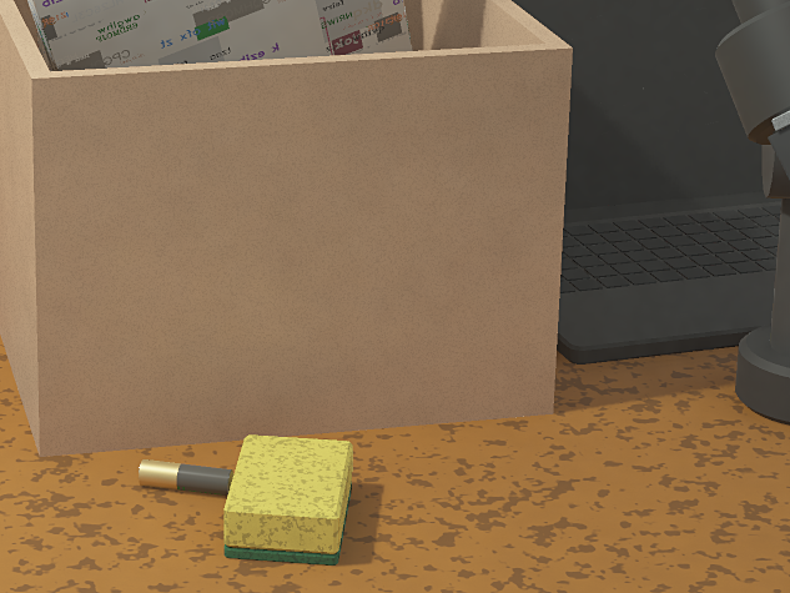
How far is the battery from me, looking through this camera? 4.2 feet
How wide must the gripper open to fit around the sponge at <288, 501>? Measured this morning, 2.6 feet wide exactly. That 2.6 feet doesn't fit this picture. I'd estimate 0.2 feet.
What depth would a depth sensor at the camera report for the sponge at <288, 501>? 4 feet
